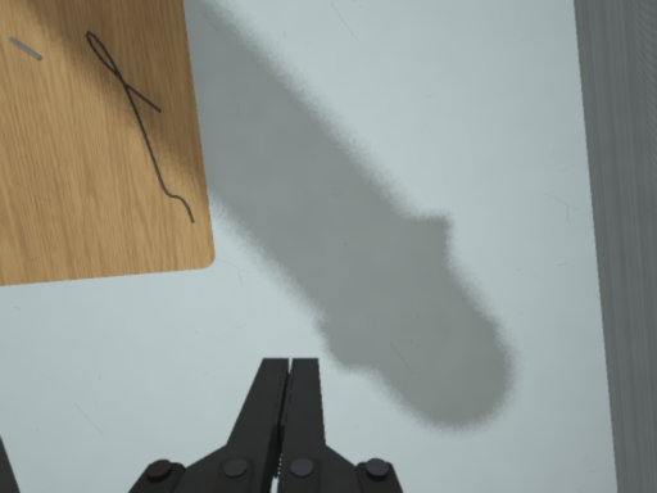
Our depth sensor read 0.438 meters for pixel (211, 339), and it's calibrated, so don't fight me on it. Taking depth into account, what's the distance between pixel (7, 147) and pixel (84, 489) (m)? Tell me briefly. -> The vector from pixel (7, 147) to pixel (84, 489) has a length of 0.424 meters.
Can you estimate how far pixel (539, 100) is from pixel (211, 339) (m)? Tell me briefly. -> A string stretched from pixel (211, 339) to pixel (539, 100) would measure 0.47 meters.
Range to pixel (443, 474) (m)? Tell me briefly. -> The distance between the lens and pixel (443, 474) is 0.47 meters.
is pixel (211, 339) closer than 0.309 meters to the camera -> Nope.
